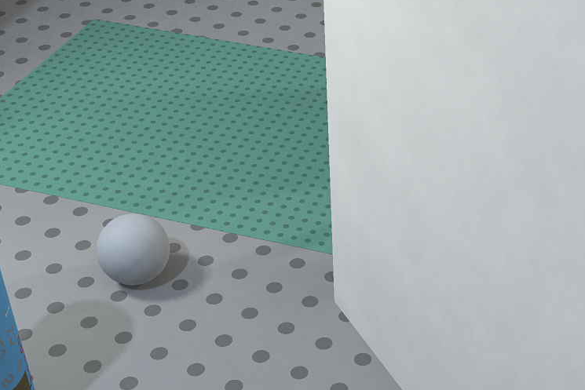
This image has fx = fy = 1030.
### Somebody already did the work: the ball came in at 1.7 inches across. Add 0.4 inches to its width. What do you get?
That would be 2.1 inches.

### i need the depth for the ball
Depth: 24.4 inches.

